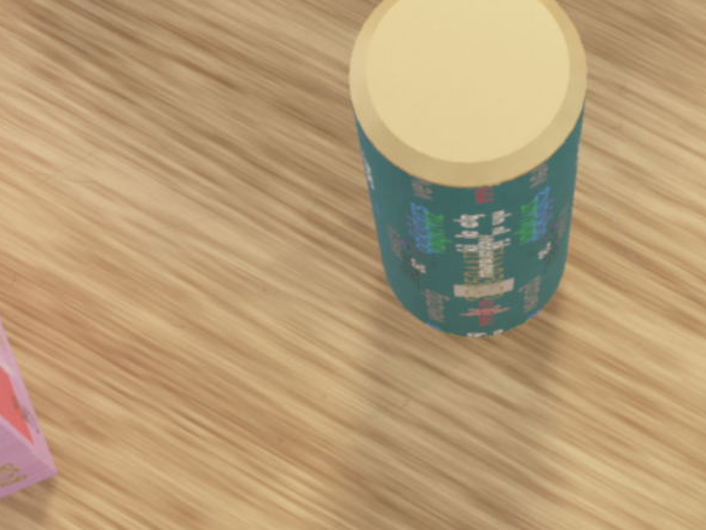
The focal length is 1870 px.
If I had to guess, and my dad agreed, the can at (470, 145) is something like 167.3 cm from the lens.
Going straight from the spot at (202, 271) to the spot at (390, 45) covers 14.8 cm.
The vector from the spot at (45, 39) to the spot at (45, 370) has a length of 10.4 cm.
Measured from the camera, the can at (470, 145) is 40.7 cm away.
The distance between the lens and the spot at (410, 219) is 44.3 cm.
